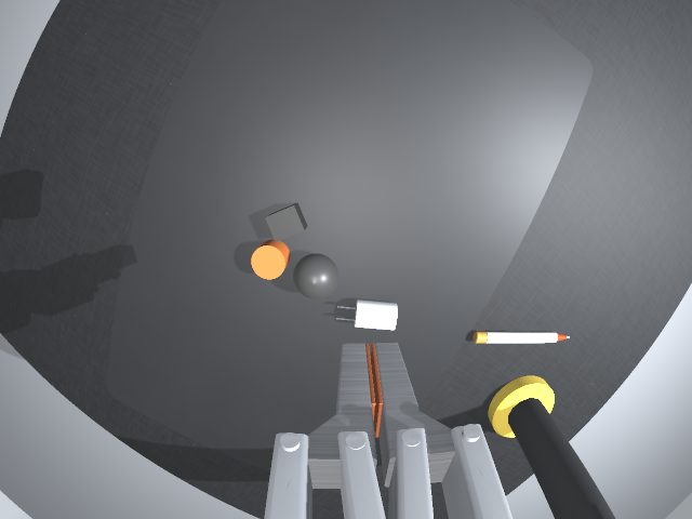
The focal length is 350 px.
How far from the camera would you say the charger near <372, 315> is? 12.9 inches
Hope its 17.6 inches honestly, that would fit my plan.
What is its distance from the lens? 12.9 inches
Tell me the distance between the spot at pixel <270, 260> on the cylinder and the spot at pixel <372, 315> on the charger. 4.3 inches
